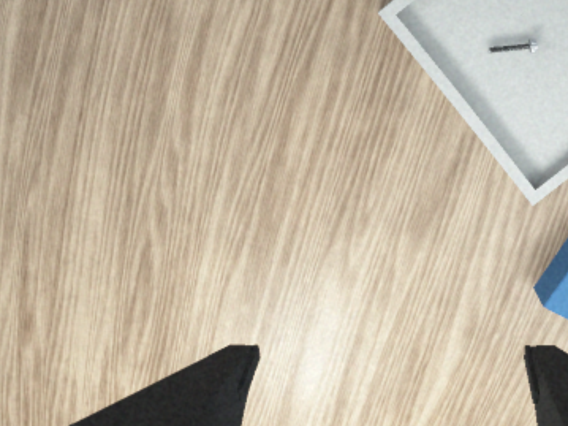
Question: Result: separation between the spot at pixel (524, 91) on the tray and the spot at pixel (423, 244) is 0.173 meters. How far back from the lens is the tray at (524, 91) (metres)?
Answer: That's 0.551 meters.

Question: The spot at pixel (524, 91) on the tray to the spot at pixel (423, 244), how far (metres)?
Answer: It comes to 0.173 meters.

